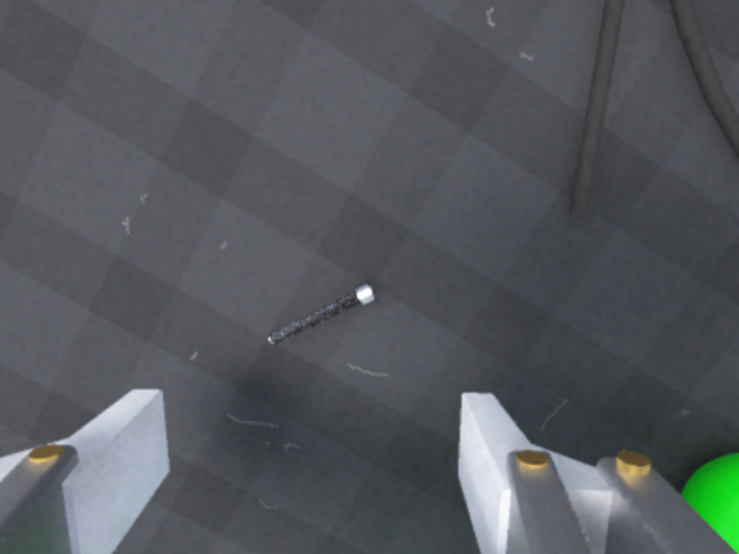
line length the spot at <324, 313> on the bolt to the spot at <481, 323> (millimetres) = 46
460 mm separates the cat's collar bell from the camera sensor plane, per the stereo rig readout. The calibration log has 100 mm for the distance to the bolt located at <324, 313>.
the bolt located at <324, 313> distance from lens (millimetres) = 100
